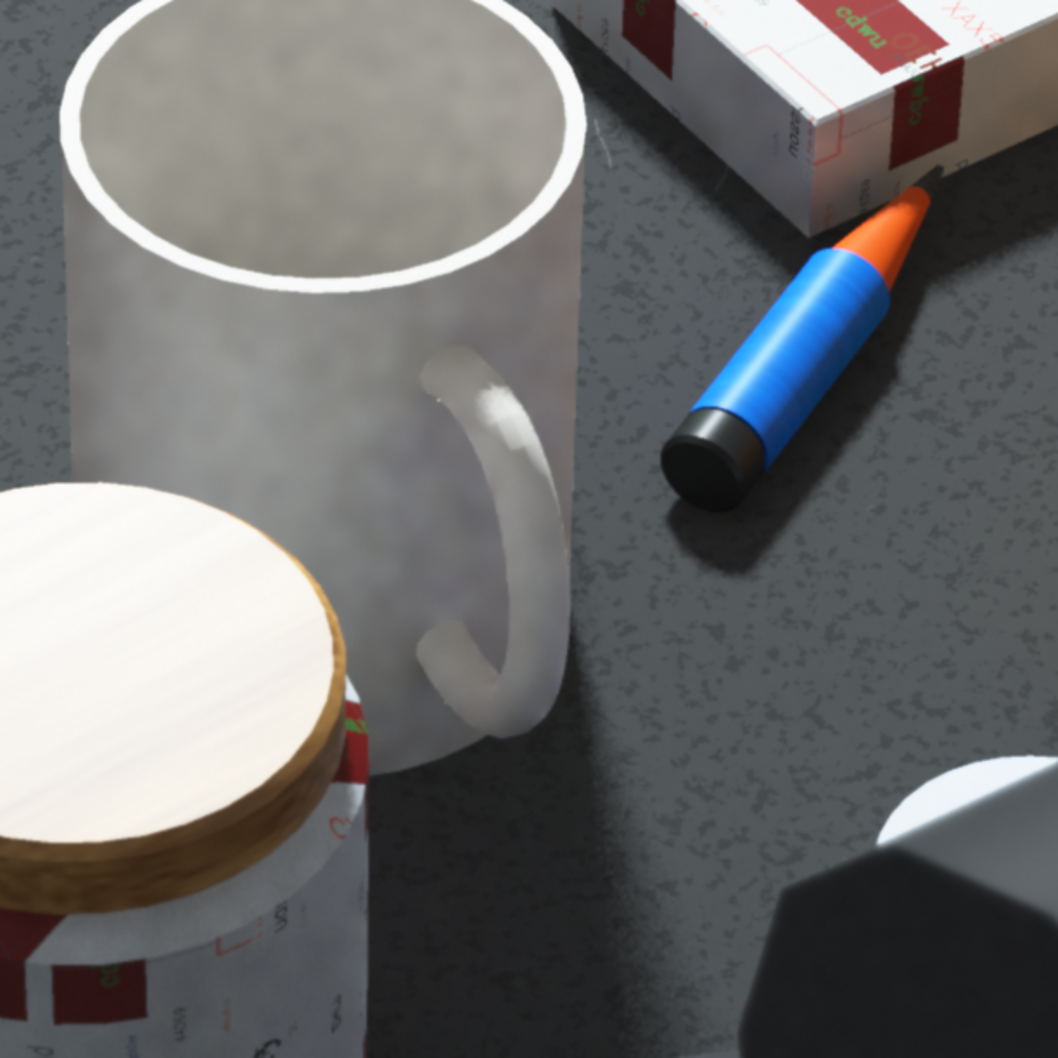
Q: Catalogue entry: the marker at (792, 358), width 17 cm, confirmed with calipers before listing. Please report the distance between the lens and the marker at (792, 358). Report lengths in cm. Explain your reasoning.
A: 17 cm can't be right, so I'll go by the picture.
Real size: about 1.7 cm
Endpoints: (776, 304), (848, 360)
Size in the image = sqrt((848 - 776)^2 + (360 - 304)^2) = 91 px
Focal length: about 6740 px
Depth = focal length * real size / size in the image = 6740 * 1.7 / 91 = 125.9 cm
